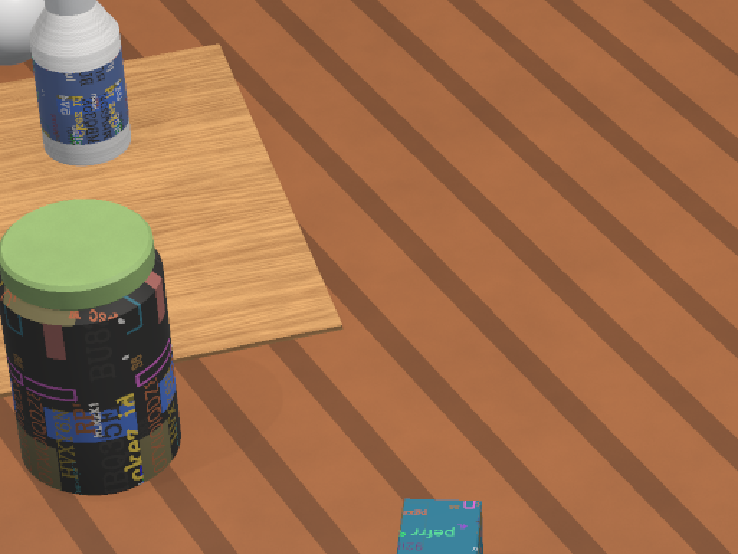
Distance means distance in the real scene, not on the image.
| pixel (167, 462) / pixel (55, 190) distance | 27 cm |
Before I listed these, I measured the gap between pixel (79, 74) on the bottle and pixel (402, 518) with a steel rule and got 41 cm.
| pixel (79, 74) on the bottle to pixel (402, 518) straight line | 41 cm |
